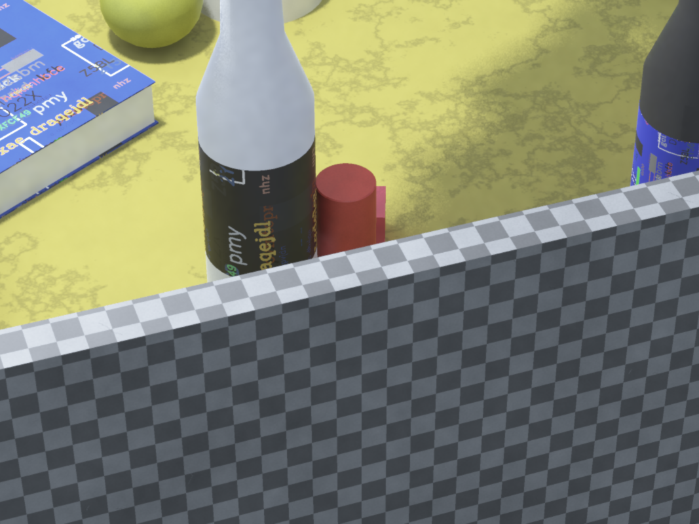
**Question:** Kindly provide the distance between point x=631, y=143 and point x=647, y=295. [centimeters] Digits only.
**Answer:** 44.3

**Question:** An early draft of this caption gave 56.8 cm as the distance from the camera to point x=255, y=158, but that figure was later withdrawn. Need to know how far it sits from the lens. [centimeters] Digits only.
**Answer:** 108

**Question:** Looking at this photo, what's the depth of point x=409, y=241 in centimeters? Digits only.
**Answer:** 81.5

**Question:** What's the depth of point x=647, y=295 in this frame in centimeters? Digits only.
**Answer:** 85.3

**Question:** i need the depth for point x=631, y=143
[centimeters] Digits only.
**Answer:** 128.5

